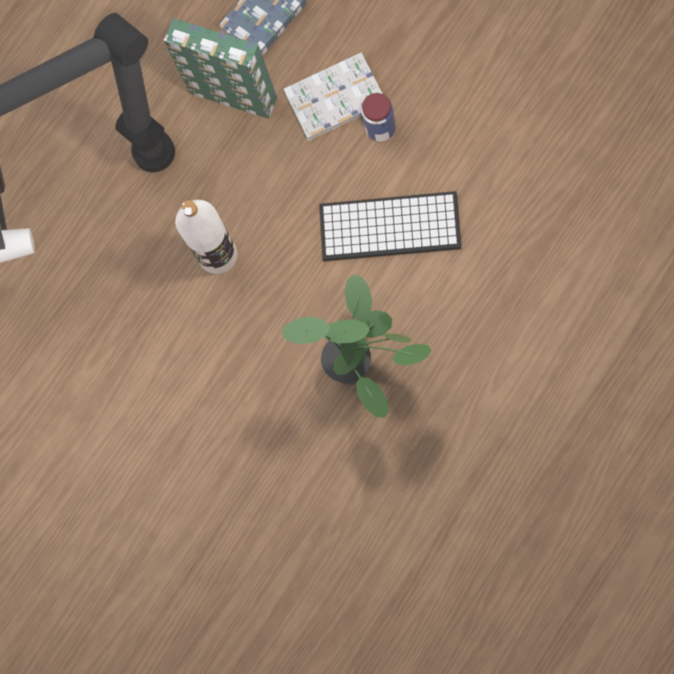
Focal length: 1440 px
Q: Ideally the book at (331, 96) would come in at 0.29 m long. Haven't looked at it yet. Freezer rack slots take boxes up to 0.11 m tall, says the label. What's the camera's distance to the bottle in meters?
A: 2.94
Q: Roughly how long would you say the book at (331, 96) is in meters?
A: 0.19
